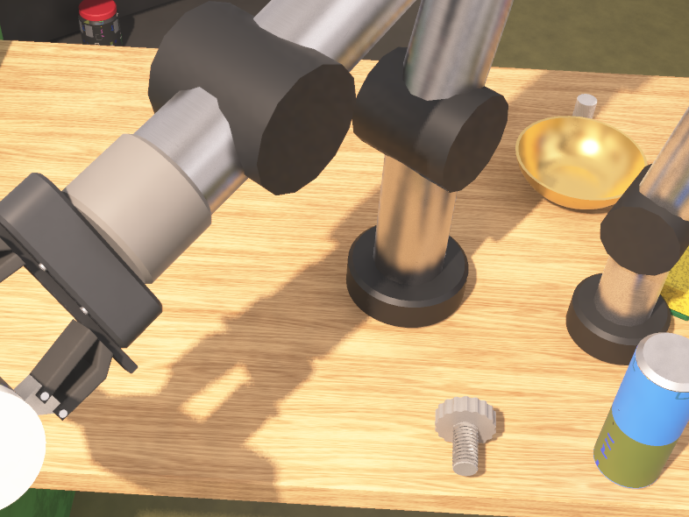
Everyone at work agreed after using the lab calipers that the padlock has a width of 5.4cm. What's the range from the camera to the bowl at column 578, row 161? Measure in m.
1.047 metres

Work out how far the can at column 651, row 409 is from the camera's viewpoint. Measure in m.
0.703 metres

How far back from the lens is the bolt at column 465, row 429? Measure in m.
0.766 metres

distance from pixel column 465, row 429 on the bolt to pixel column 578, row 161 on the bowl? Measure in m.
0.397 metres

